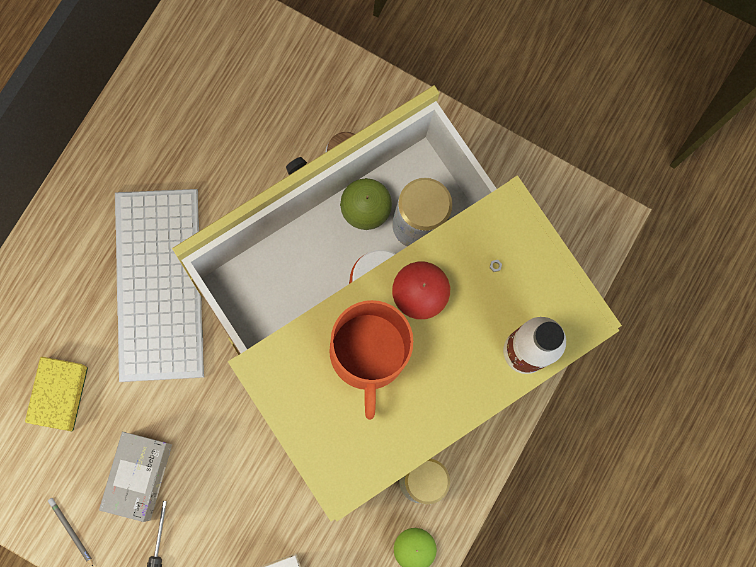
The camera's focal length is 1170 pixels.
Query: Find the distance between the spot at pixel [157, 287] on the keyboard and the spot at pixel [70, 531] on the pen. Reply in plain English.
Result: approx 39 cm
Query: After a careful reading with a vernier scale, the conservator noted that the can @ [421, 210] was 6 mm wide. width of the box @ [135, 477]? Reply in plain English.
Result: 8 cm, roughly.
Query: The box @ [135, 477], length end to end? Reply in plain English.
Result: 12 cm.
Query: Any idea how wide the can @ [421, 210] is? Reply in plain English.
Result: That 6 mm doesn't fit this picture. I'd estimate 6 cm.
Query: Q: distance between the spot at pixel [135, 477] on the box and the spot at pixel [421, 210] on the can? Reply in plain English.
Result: Estimated: 63 cm.
